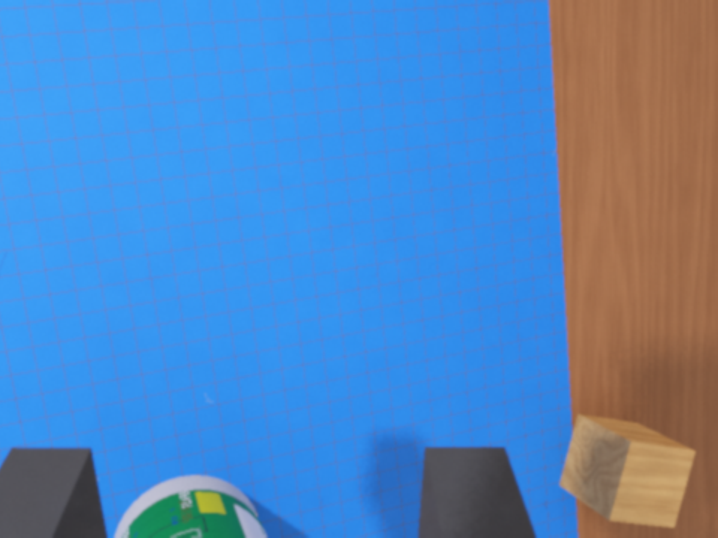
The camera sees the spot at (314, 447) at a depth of 13.4 in.
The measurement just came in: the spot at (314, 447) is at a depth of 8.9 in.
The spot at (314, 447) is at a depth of 8.9 in.
